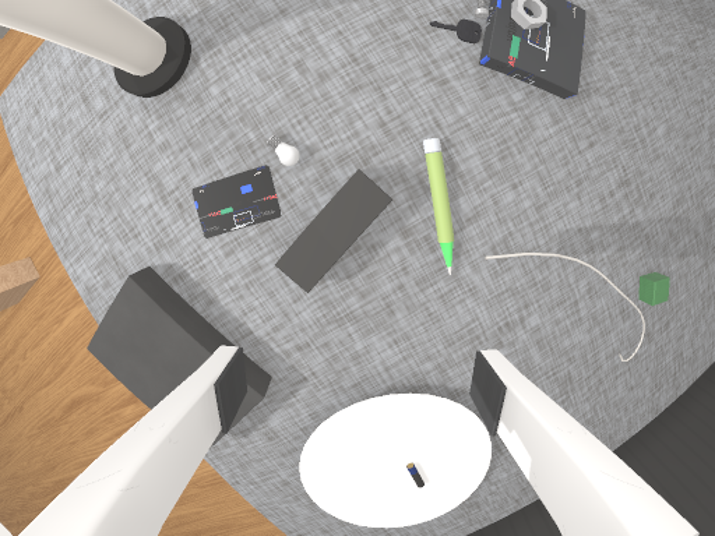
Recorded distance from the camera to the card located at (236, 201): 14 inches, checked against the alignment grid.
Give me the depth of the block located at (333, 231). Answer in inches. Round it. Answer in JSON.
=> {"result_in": 13}
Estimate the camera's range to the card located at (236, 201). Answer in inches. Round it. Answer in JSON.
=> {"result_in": 14}
